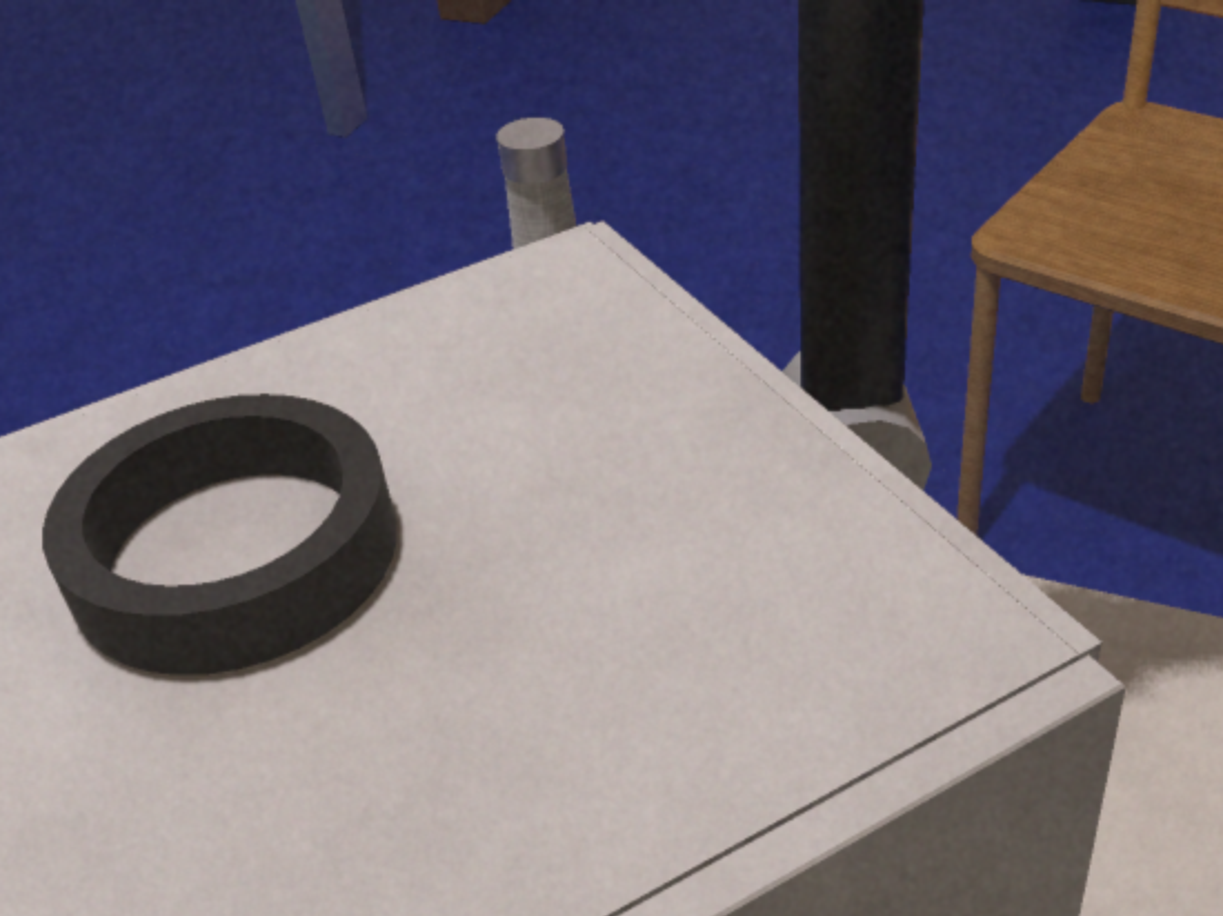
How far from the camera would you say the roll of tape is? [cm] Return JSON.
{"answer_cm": 40.2}
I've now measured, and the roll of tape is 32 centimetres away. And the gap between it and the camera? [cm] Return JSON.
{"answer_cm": 32}
